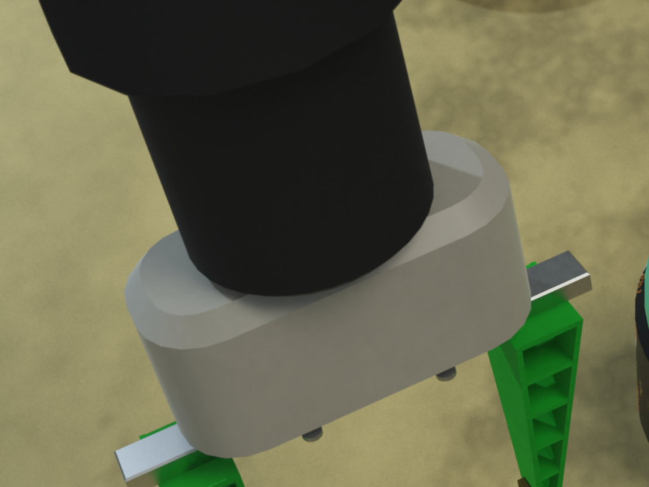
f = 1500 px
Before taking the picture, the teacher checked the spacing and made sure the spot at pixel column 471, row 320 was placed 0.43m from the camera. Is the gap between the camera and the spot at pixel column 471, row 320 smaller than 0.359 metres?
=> no
